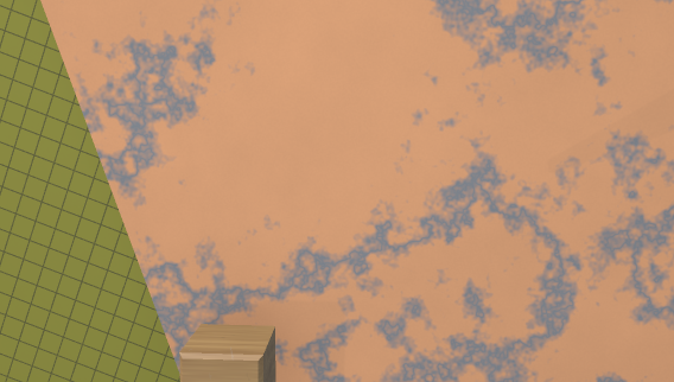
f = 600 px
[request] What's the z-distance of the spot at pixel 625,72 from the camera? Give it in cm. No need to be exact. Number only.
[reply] 22
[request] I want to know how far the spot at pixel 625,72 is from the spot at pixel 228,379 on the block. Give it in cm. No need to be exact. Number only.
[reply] 18
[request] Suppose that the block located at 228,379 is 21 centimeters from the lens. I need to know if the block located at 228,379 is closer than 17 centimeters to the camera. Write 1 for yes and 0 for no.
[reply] 0
